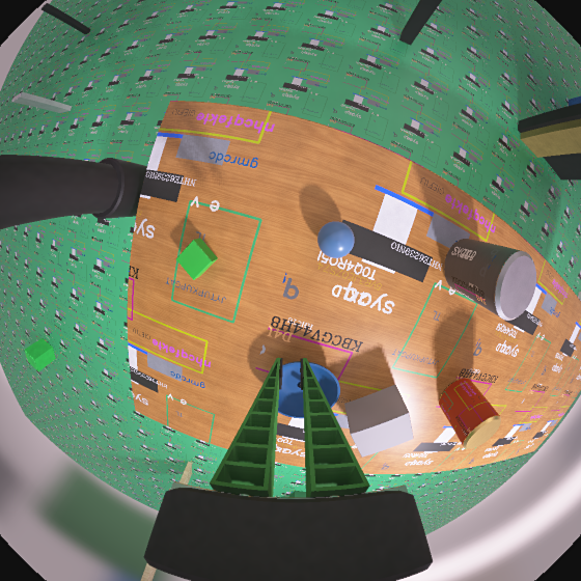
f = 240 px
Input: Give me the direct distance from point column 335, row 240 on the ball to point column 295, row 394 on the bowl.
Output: Roughly 23.3 cm.
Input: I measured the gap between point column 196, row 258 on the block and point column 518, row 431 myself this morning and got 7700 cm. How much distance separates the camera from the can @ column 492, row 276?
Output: Roughly 17 cm.
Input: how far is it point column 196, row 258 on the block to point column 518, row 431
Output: 7700 cm can't be right. It looks like about 93.7 cm.
